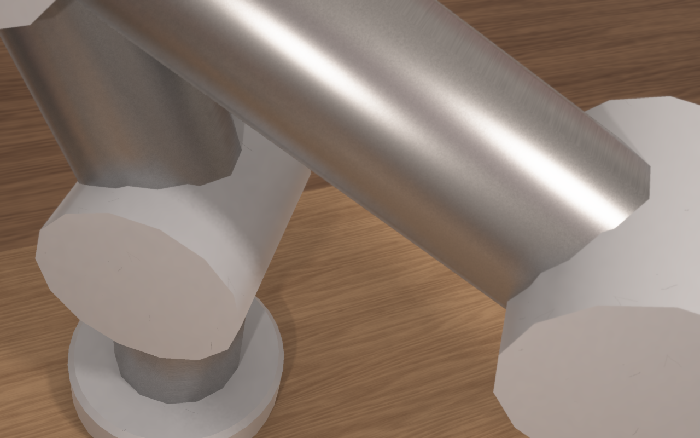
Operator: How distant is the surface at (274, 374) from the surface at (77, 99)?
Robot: 10.1 inches
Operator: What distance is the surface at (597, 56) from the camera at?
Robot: 92.4 inches
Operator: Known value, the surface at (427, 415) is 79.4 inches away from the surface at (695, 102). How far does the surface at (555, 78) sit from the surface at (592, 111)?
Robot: 78 inches
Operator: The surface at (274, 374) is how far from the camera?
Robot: 20.6 inches
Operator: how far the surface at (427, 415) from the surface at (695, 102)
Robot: 79.4 inches
